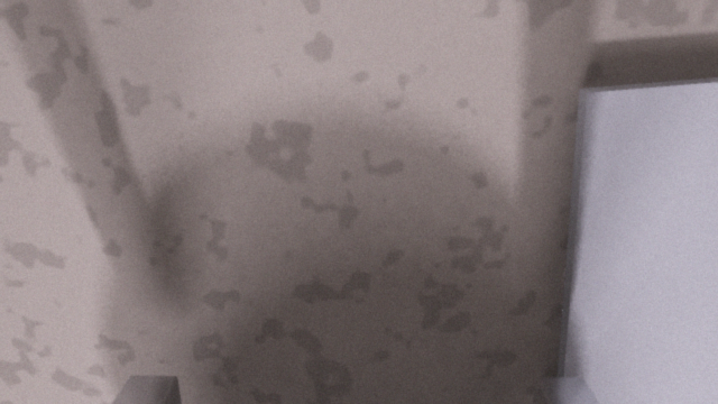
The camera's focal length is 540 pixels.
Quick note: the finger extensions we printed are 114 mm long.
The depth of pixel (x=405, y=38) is 81 mm.
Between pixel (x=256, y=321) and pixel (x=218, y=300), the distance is 8 mm.
